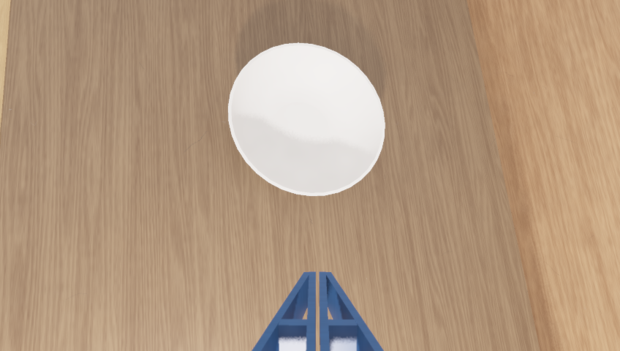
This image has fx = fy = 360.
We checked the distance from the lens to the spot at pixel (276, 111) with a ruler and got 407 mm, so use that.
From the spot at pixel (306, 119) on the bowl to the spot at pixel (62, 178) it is 251 mm.
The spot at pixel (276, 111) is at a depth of 407 mm.
